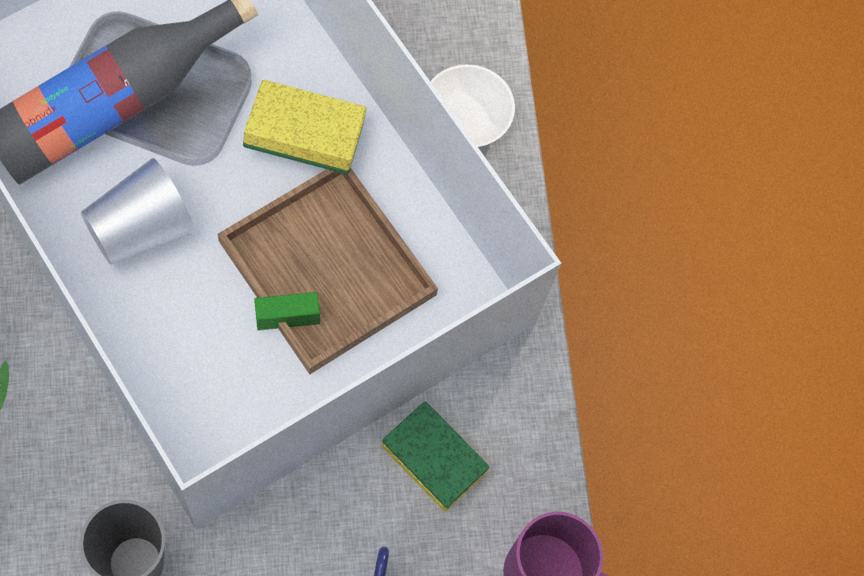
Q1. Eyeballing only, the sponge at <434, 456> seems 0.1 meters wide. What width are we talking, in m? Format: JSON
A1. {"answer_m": 0.06}

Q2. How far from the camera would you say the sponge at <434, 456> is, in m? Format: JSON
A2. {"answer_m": 1.47}

